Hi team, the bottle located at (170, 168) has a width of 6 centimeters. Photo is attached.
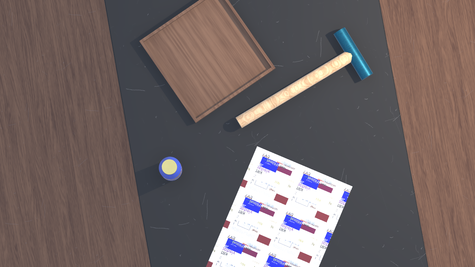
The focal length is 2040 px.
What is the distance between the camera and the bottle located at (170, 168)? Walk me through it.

Actual size ≈ 6.0 cm, as given
Opposite edges: (161, 174), (179, 162)
Size in the image = sqrt((179 - 161)^2 + (174 - 162)^2) = 22 px
Distance from the camera = focal length * actual size / size in the image = 2040 * 6.0 / 22 = 556.4 cm
